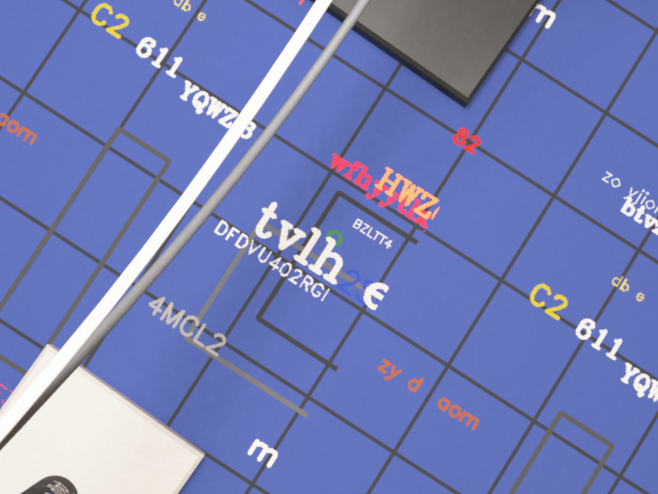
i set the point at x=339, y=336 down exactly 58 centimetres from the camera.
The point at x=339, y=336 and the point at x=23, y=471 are 16.6 centimetres apart.
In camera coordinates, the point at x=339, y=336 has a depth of 58 centimetres.
